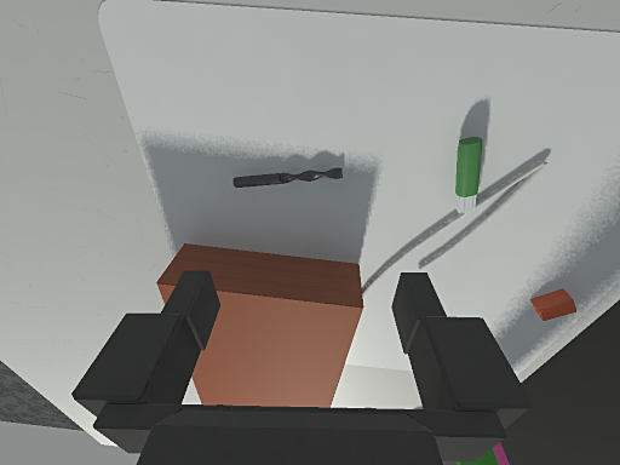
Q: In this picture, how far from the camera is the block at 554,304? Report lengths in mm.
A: 254
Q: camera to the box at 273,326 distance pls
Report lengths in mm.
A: 242
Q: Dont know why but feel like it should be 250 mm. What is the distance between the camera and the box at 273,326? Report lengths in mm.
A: 242
